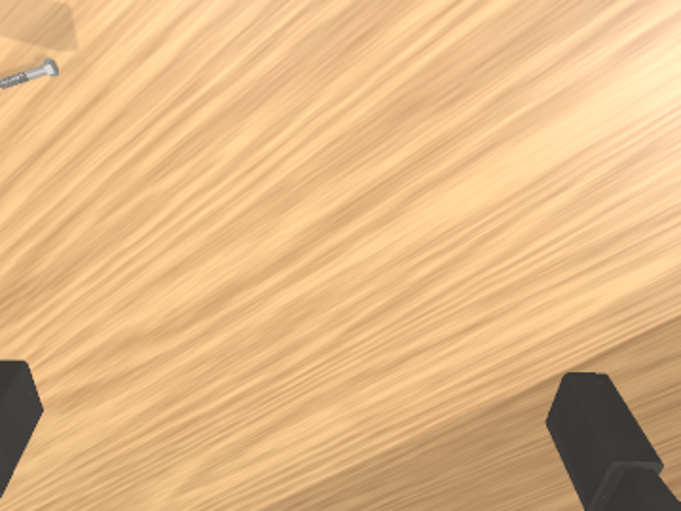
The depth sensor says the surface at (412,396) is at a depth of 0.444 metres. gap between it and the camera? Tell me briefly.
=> Depth: 0.444 metres.
